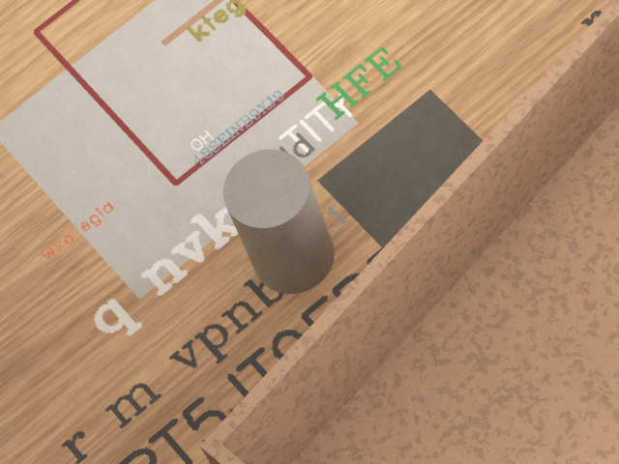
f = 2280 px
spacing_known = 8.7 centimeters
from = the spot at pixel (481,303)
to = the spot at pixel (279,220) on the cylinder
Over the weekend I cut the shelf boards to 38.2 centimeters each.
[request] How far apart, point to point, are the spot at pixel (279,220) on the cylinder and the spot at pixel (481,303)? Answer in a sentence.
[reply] I get 8.7 centimeters.
